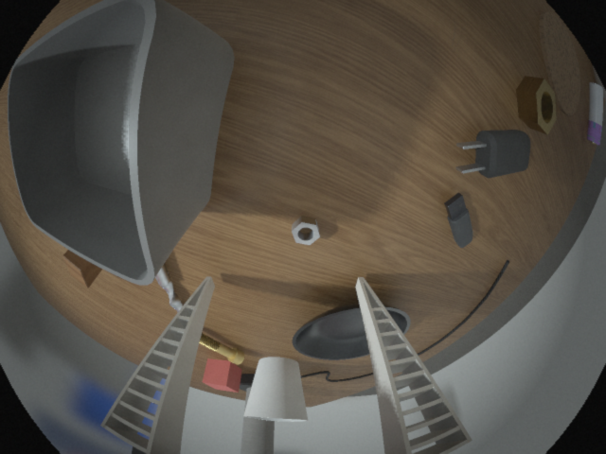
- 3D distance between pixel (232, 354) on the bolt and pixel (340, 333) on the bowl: 5 inches.
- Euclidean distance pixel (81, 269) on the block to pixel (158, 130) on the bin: 7 inches.
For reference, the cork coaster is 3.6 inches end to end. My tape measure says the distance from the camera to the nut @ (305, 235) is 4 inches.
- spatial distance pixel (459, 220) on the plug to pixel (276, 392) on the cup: 8 inches.
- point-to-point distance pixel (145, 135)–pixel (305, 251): 4 inches.
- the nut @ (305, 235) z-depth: 4 inches.
